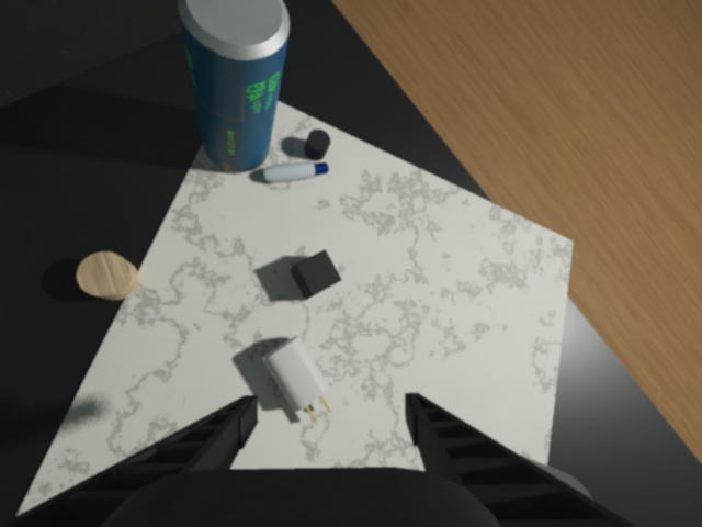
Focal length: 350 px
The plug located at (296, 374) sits 10 in from the camera.
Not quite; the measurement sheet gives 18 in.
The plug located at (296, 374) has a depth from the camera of 18 in.
